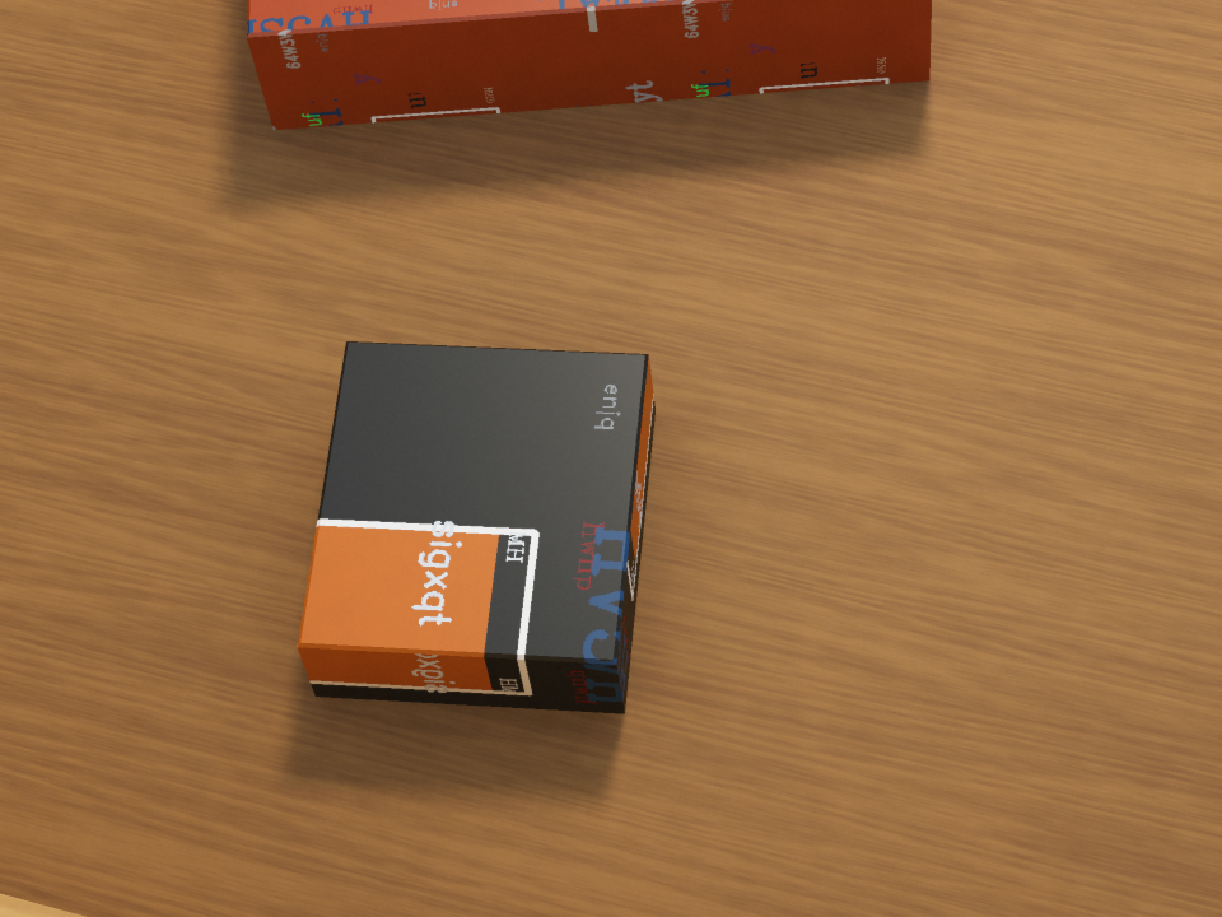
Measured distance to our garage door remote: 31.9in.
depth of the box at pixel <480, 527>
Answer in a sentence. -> Its depth is about 27.7in.
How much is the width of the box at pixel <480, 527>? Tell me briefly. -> Close to 2.9in.
